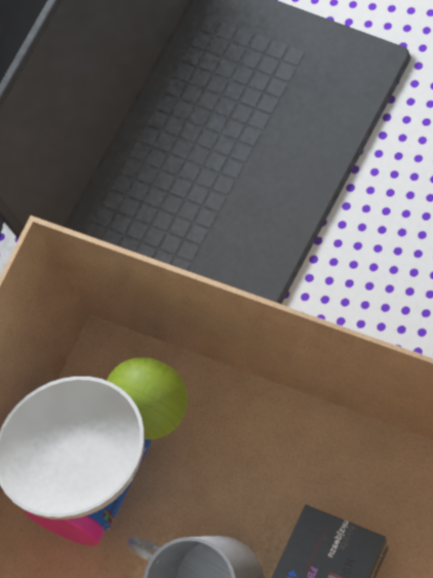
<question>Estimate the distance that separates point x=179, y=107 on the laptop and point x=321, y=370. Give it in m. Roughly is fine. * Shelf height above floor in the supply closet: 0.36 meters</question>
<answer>about 0.4 meters</answer>
